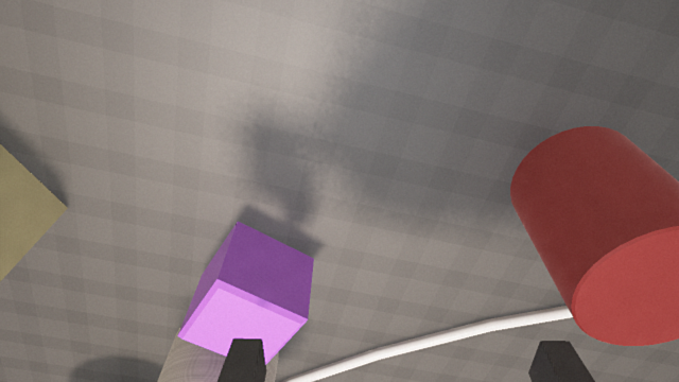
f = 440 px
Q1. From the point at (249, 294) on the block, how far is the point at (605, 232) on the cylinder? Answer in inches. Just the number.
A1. 3.5

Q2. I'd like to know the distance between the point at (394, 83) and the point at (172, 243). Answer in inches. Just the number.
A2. 3.6

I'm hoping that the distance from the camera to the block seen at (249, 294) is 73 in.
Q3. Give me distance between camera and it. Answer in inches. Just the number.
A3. 4.9

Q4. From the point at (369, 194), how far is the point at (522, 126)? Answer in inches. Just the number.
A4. 1.9

